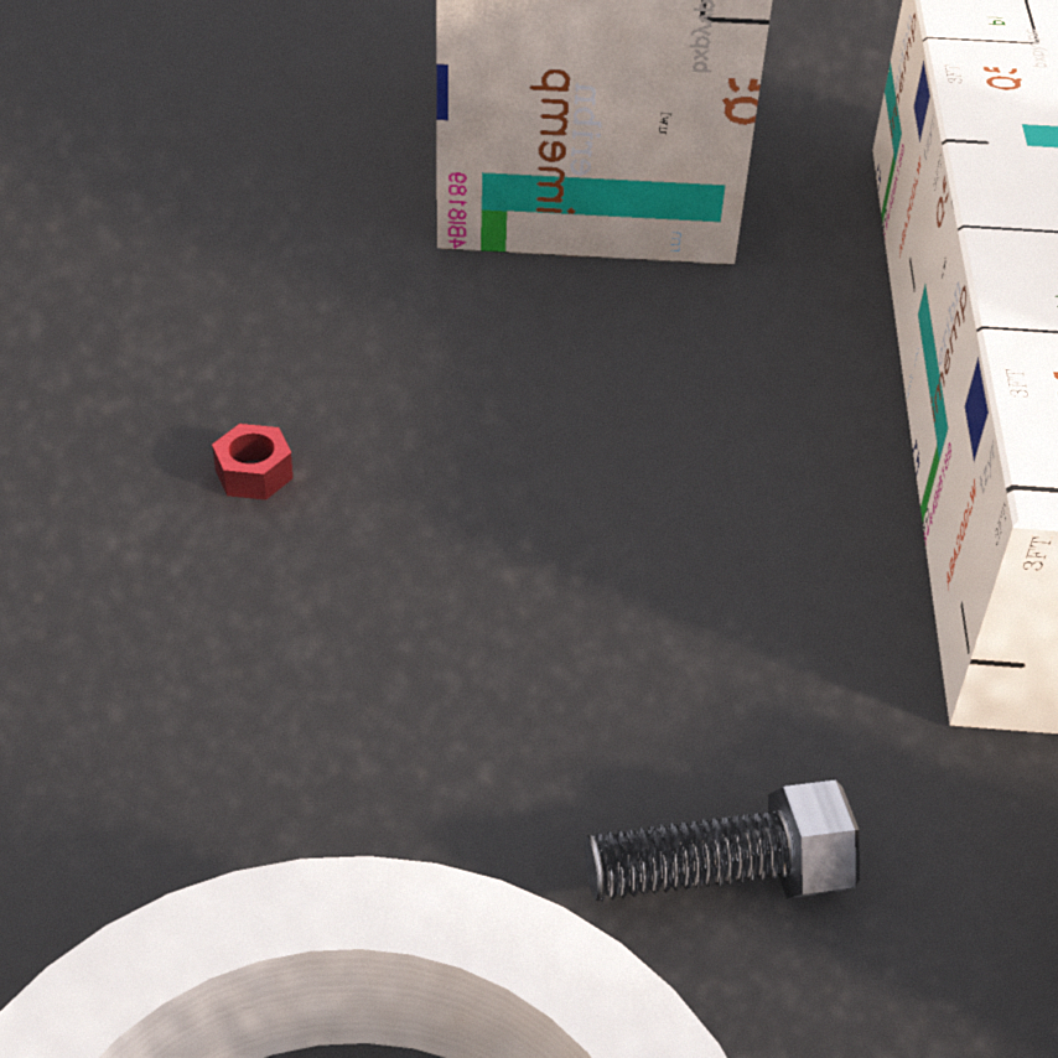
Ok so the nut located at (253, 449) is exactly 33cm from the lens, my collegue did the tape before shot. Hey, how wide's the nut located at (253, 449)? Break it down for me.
Distance from the camera = 33.0 cm (your figure)
Endpoints: (214, 466), (289, 457)
Size in the image = sqrt((289 - 214)^2 + (466 - 457)^2) = 76 px
Focal length ≈ 1760 px
True size = distance from the camera * size in the image / focal length = 33.0 * 76 / 1760 = 1.4 cm
